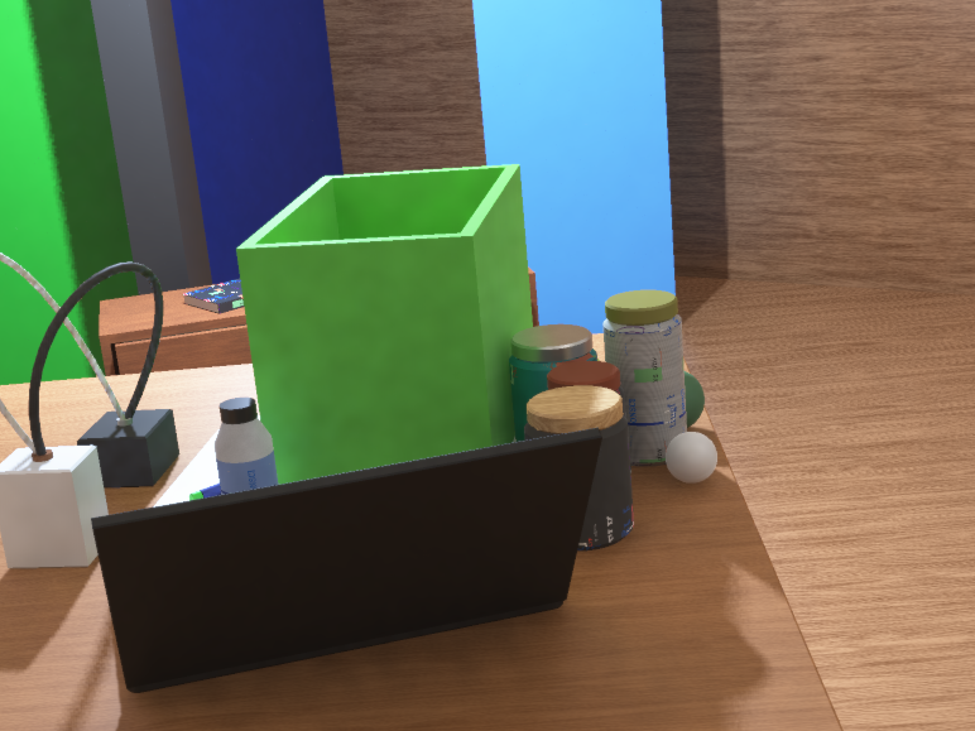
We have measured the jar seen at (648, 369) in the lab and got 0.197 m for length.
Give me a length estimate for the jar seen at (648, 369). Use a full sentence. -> The overall length of the jar seen at (648, 369) works out to 0.197 m.
